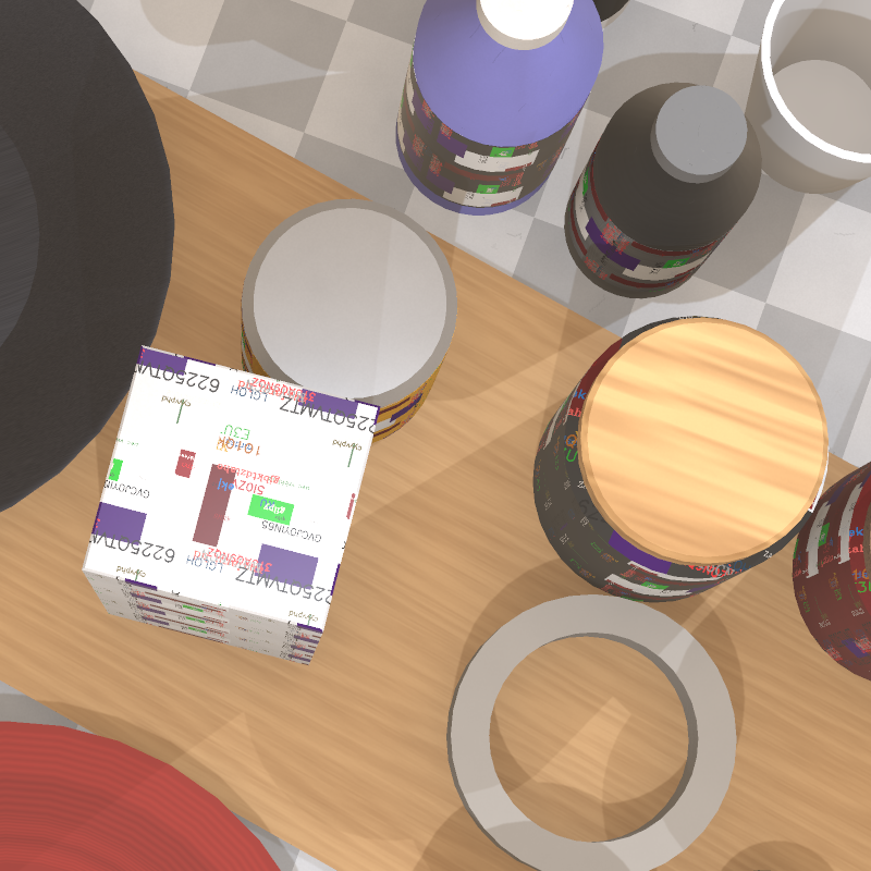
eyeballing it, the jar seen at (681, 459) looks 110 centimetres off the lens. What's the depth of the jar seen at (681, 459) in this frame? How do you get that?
Actual size ~ 8.8 cm
Edges: (587, 369), (773, 554)
Size in the image = sqrt((773 - 587)**2 + (554 - 369)**2) = 262 px
Focal length ~ 3040 px
Depth = focal length * actual size / size in the image = 3040 * 8.8 / 262 = 102.1 cm
